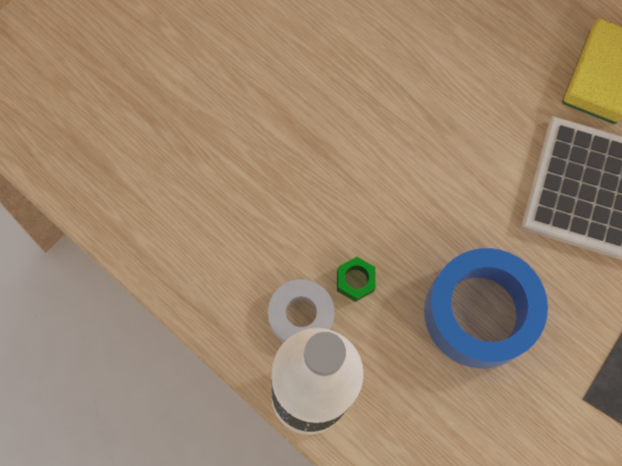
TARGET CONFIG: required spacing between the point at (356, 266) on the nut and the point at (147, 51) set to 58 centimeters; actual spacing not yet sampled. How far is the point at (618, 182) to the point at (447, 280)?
Close to 22.6 centimeters.
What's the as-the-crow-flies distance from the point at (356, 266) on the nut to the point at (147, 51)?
About 33.8 centimeters apart.
